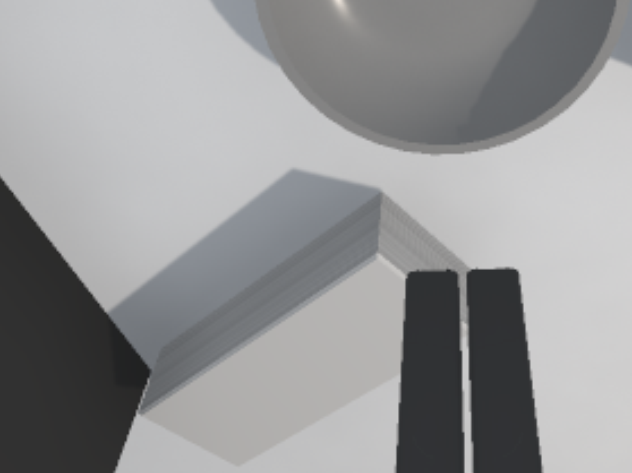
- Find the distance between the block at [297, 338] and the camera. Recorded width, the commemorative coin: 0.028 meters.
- That's 0.227 meters.
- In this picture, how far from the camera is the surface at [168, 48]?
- It's 0.201 meters away.
